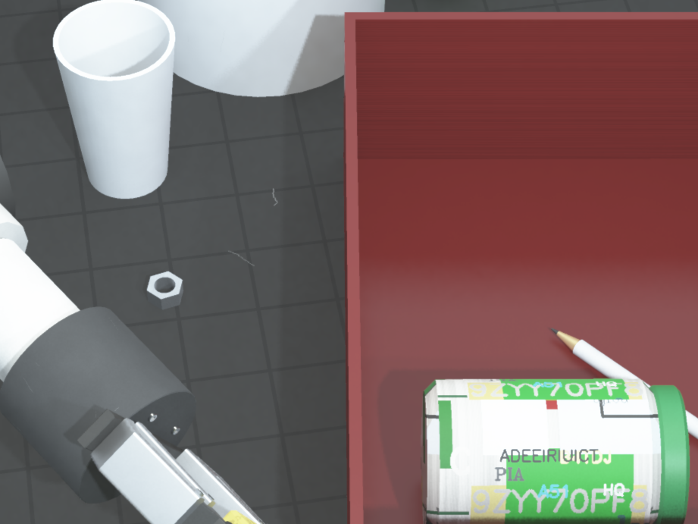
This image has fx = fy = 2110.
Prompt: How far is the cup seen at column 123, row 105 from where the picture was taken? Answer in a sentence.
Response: That's 124.6 centimeters.

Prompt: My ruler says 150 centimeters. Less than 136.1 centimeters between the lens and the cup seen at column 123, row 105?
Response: no

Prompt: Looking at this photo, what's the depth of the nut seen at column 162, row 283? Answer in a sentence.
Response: It's 152.2 centimeters away.

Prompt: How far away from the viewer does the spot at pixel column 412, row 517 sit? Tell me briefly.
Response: 138.8 centimeters.

